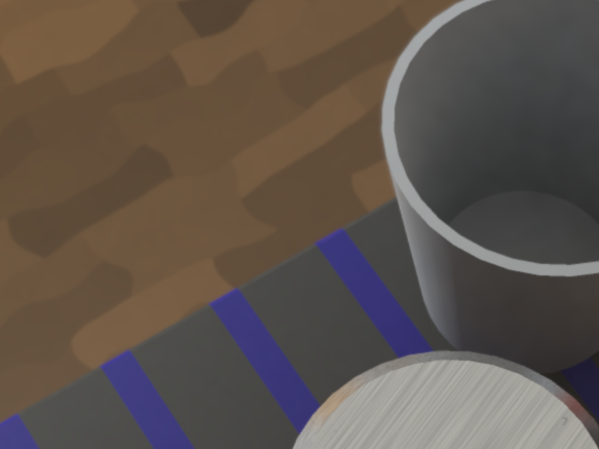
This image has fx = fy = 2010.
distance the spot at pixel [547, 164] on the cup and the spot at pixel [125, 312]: 1.001 m.
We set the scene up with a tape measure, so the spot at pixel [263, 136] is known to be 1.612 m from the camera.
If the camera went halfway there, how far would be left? 0.806 m.
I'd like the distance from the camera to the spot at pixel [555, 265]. 0.471 m.
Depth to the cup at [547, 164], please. 0.563 m.
